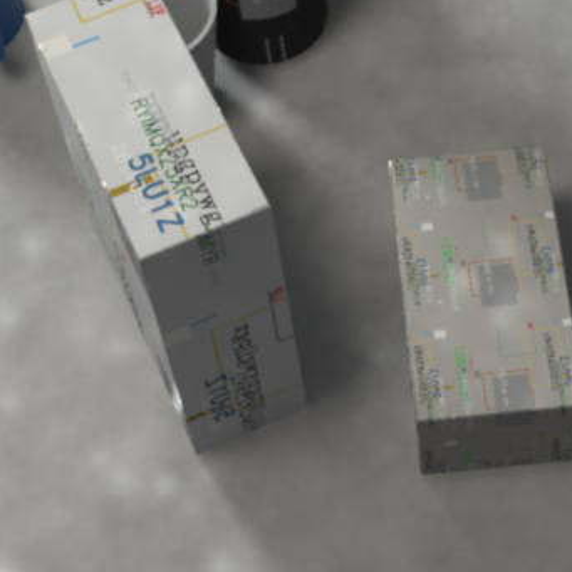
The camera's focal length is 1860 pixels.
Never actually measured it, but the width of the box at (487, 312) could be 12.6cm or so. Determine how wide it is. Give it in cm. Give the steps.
Distance from the camera ≈ 100.7 cm
Edge pixels: (404, 318), (569, 301)
Apparent span = sqrt((569 - 404)^2 + (318 - 301)^2) = 166 px
Actual span = distance from the camera * apparent span / focal length = 100.7 * 166 / 1860 = 9.0 cm
